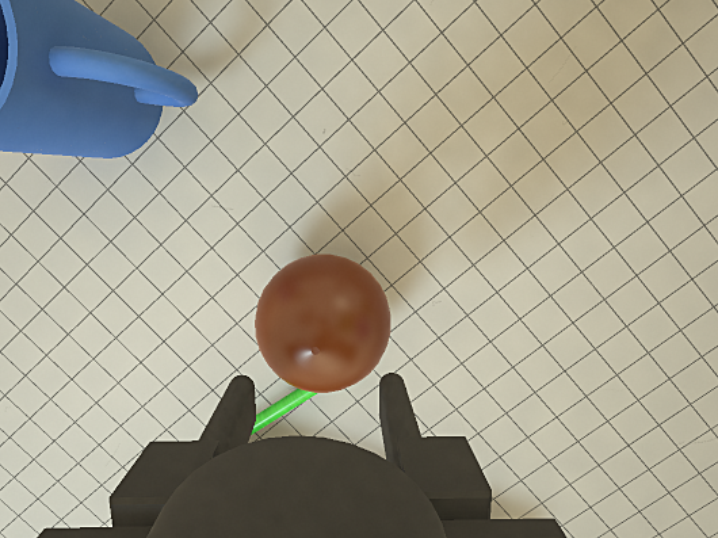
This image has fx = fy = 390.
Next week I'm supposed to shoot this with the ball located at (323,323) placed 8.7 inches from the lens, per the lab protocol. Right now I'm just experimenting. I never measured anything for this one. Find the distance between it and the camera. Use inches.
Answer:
6.3 inches
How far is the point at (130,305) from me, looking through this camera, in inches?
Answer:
9 inches
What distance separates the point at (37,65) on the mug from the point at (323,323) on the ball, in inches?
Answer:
5.3 inches
